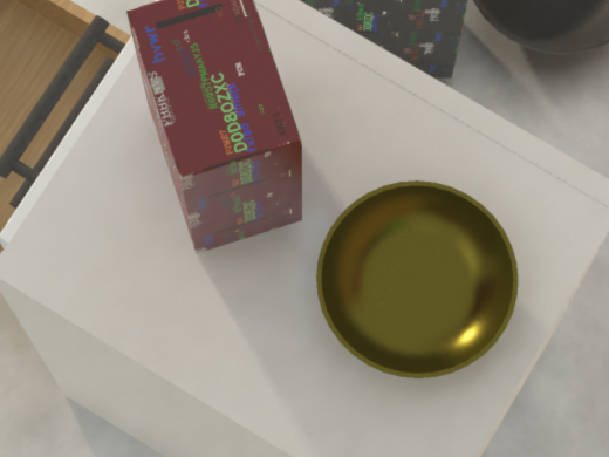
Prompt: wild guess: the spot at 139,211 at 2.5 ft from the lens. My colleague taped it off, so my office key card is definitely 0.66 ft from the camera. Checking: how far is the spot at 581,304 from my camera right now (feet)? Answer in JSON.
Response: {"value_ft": 5.9}

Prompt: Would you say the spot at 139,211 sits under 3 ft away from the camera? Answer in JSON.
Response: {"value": false}

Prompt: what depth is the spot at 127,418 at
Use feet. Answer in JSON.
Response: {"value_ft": 5.5}

